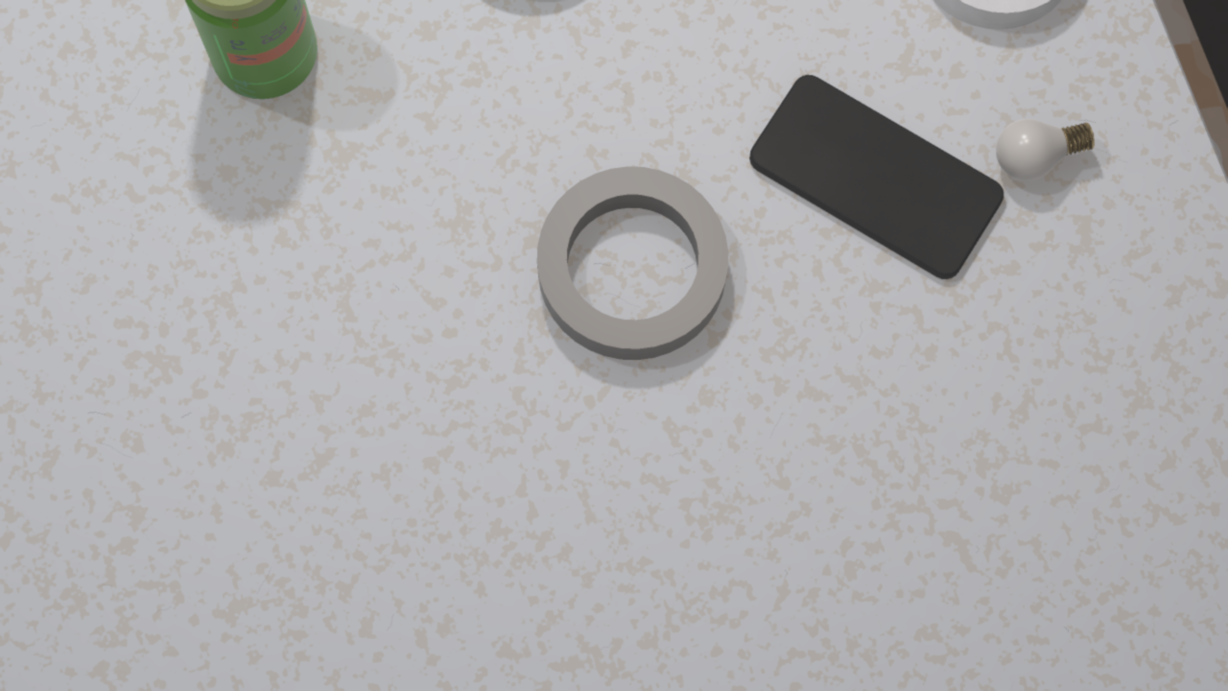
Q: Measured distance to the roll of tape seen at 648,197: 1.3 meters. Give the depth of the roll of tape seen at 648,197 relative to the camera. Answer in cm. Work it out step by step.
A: Distance from the camera = 130.0 cm (your figure)
So the depth is 130.0 cm.
